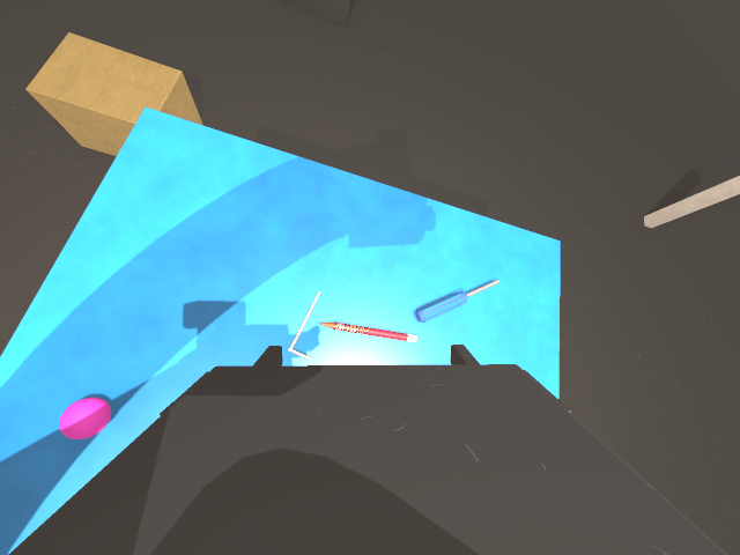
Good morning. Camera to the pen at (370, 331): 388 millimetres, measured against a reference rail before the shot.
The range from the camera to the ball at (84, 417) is 281 millimetres.
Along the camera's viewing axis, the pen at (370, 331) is 388 millimetres out.
